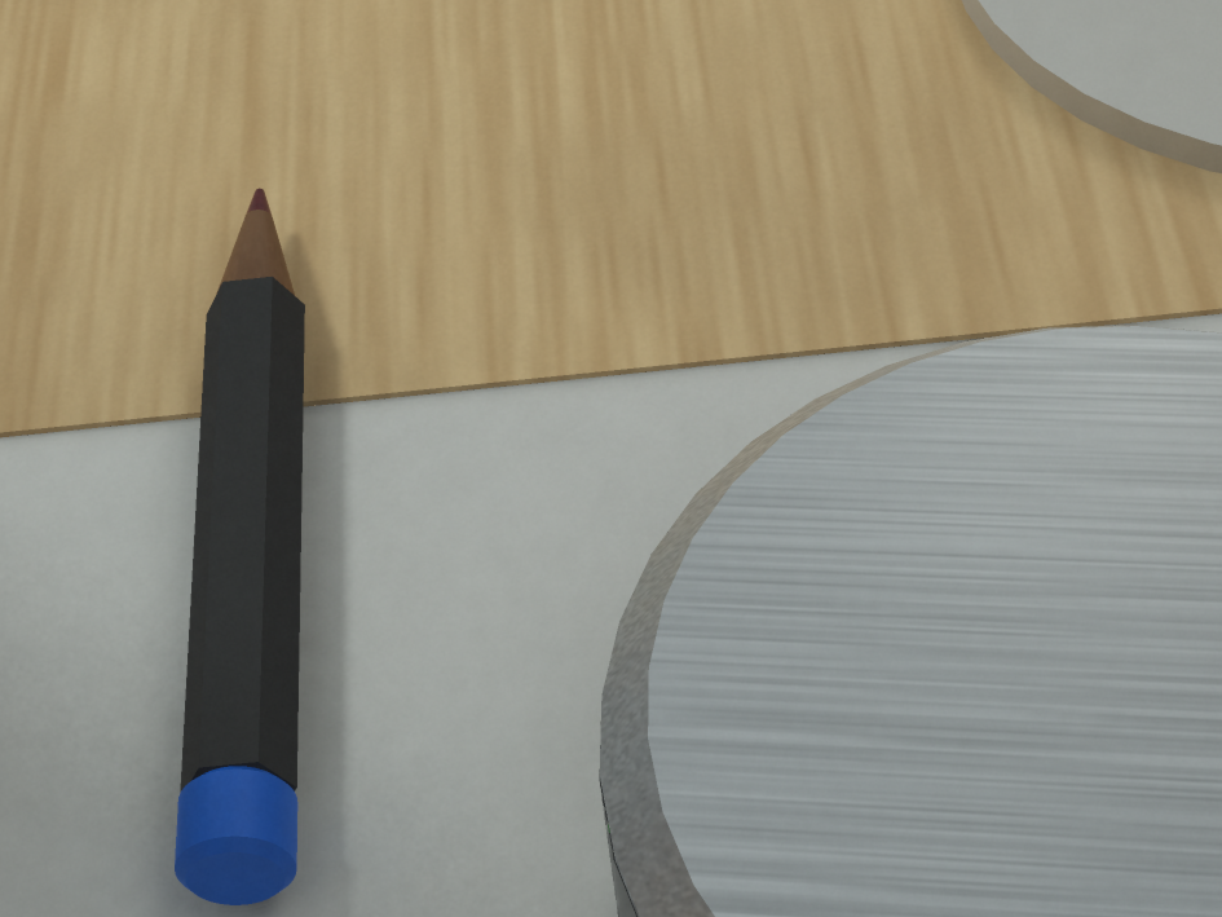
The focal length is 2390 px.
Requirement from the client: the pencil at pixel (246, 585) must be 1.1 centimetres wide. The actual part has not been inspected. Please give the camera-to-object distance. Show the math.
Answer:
Actual size ~ 1.0 cm
Edge pixels: (195, 546), (301, 547)
Size in pixels = sqrt((301 - 195)**2 + (547 - 546)**2) = 106 px
Distance from the camera = focal length * actual size / size in pixels = 2390 * 1.0 / 106 = 22.5 cm
